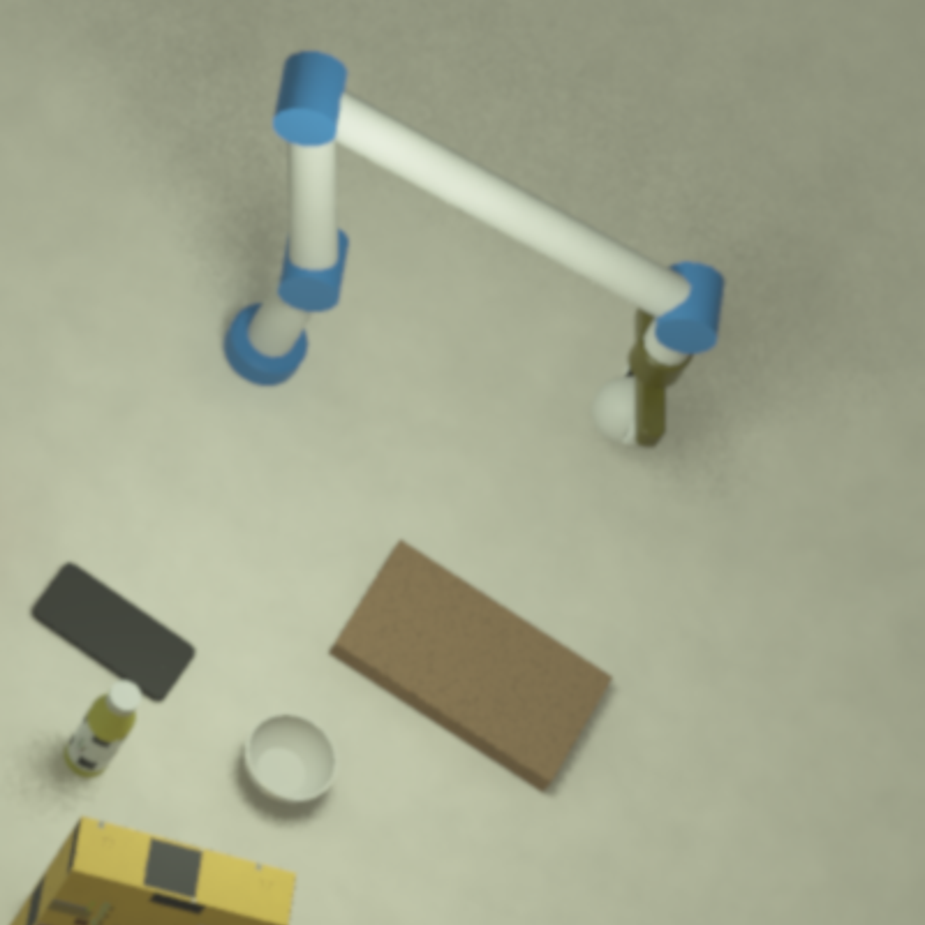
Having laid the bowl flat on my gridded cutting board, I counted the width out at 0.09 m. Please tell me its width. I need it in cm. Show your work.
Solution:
Actual span = 9.0 cm (given)
So the width is 9.0 cm.
